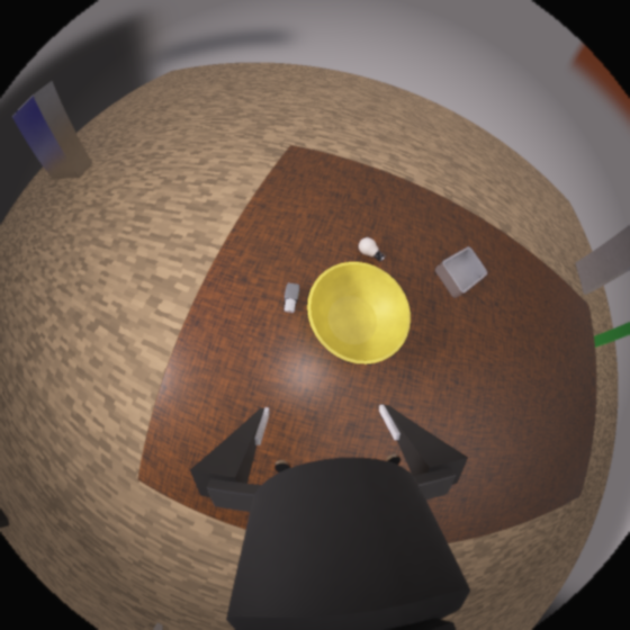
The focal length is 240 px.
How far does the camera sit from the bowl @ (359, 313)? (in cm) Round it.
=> Approx. 31 centimetres
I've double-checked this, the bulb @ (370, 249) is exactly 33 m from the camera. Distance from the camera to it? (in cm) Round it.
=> It looks closer to 33 centimetres, so I'd double-check that 33 m.
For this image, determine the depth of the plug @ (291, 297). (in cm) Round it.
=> Approx. 30 centimetres
